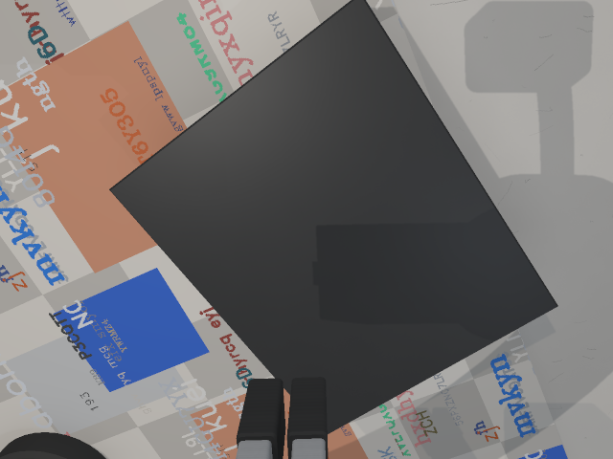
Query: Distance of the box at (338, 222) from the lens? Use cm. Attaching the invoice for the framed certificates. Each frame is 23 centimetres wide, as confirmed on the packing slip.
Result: 21.3 centimetres or so.
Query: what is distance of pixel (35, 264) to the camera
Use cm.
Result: Looks like 29.9 centimetres.
